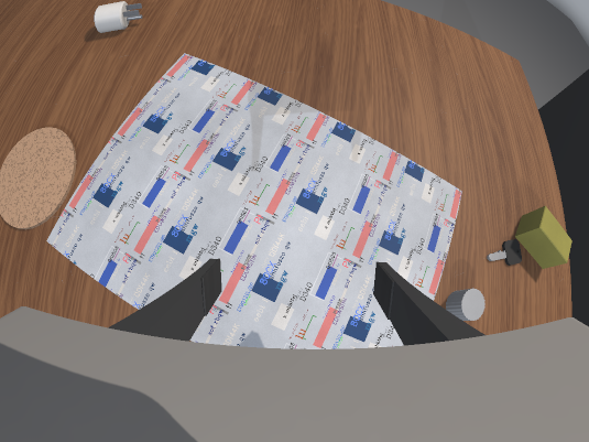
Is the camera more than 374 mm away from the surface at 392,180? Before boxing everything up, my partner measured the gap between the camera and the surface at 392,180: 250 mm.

No

